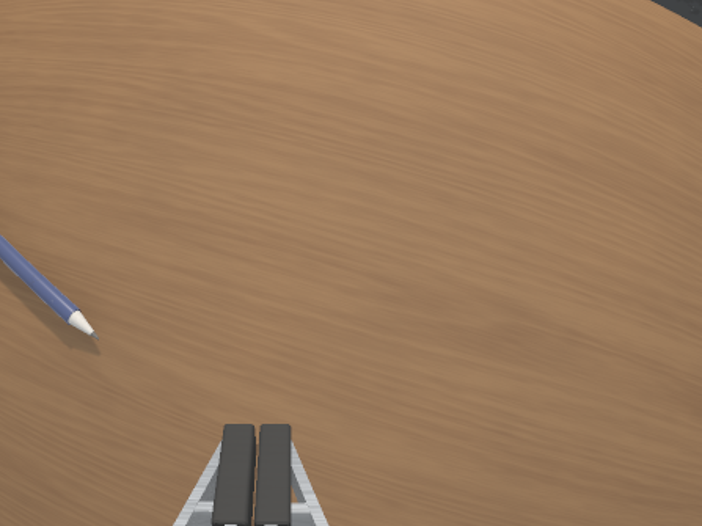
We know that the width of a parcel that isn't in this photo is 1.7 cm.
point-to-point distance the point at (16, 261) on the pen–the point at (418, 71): 19.4 cm
